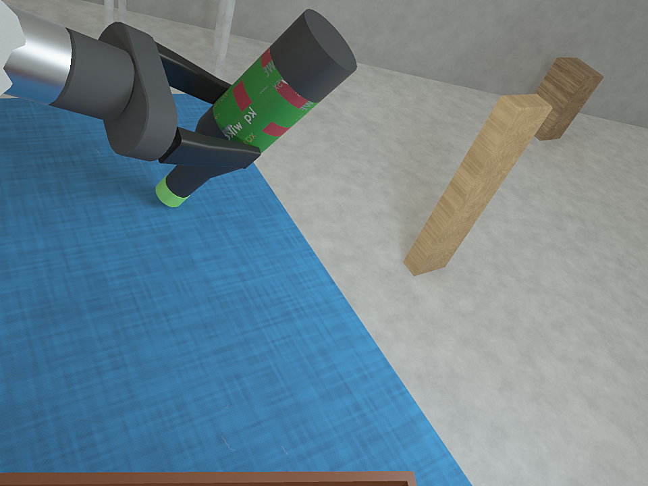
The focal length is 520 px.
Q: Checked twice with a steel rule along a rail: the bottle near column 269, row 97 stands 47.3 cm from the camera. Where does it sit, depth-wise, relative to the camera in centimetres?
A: 47.3
